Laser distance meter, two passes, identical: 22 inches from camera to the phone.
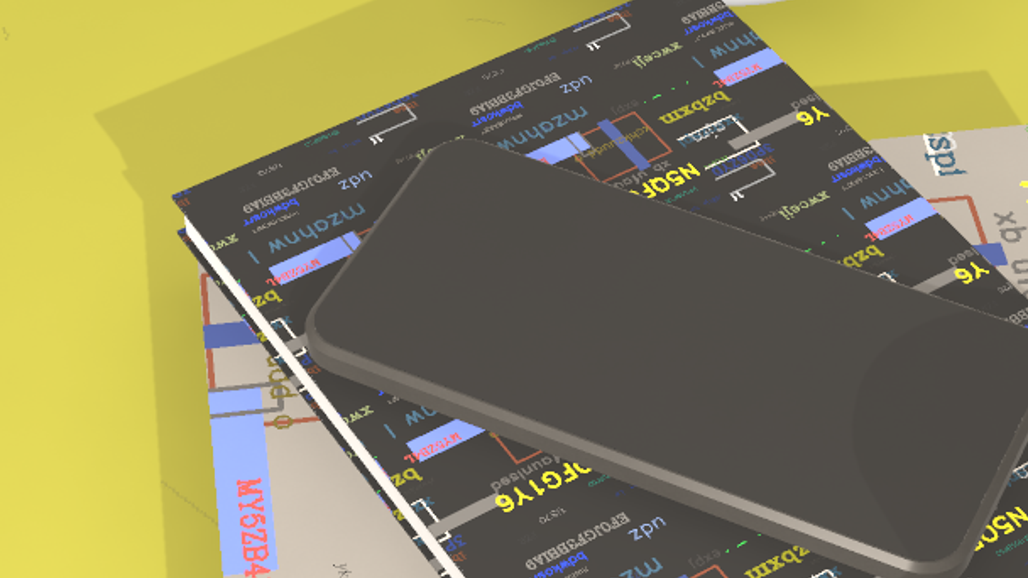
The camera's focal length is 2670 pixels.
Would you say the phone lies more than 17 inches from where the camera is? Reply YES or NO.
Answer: YES
